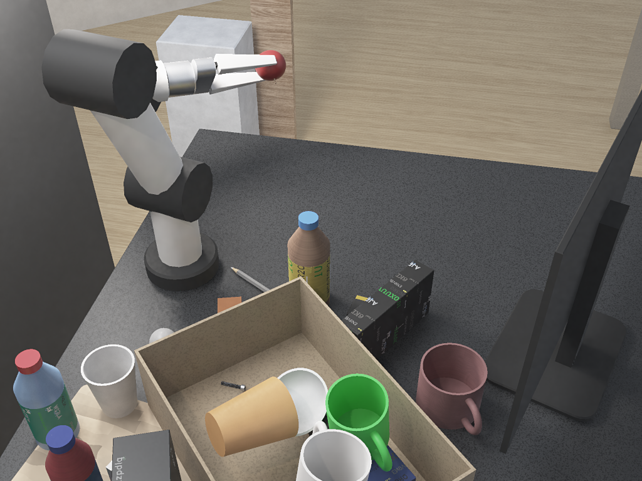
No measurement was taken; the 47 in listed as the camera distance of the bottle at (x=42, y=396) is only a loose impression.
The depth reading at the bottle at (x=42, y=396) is 36 in.
